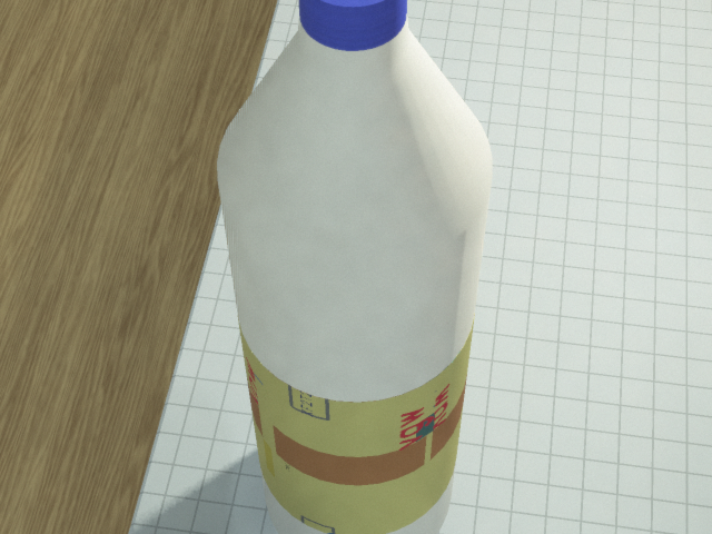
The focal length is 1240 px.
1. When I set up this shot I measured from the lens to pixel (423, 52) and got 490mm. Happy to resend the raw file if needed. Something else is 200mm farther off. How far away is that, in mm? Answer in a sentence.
It works out to 690mm.
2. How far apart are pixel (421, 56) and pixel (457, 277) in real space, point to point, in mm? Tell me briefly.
Straight line: 103mm.
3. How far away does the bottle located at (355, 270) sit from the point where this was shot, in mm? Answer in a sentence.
It's 500mm away.
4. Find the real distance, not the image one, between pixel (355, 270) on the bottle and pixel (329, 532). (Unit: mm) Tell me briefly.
Straight line: 258mm.
